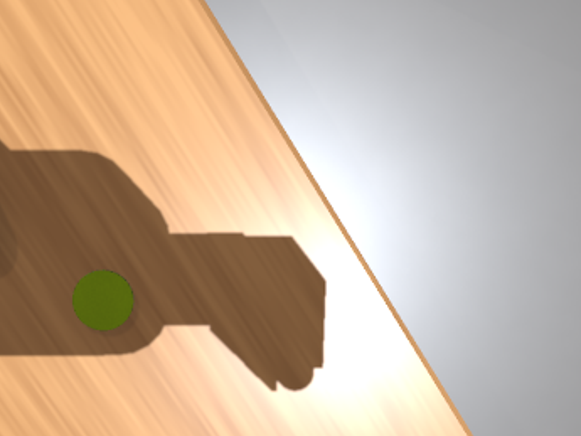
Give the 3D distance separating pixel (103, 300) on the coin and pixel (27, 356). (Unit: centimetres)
3.1 cm.
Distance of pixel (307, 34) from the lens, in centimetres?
86.5 cm.
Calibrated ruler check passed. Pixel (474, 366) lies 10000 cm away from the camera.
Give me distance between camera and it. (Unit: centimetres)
10000 cm can't be right. It looks like about 91.4 cm.
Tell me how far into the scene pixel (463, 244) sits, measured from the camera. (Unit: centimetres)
90.3 cm.
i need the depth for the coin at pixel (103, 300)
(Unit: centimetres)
21.9 cm.
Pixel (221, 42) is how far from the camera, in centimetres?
22.2 cm.
